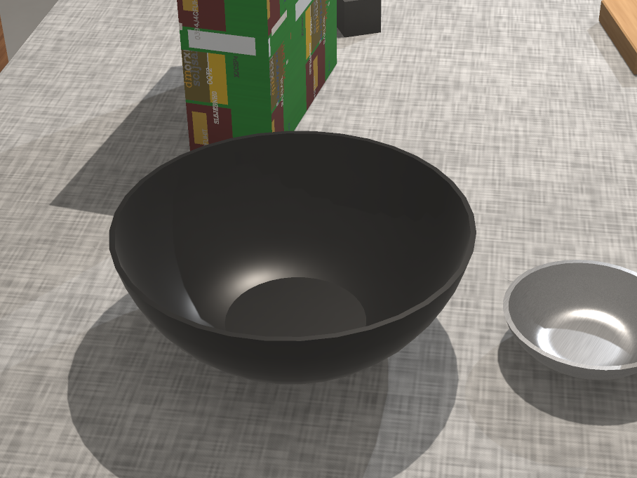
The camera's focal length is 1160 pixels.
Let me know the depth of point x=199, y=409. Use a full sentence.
The depth of point x=199, y=409 is 60.7 centimeters.

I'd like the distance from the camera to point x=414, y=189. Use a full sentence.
In camera coordinates, point x=414, y=189 has a depth of 67.6 centimeters.

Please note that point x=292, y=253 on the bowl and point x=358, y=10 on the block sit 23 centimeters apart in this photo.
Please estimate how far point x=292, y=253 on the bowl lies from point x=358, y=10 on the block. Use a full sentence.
The segment joining point x=292, y=253 on the bowl and point x=358, y=10 on the block has a length of 23 centimeters.

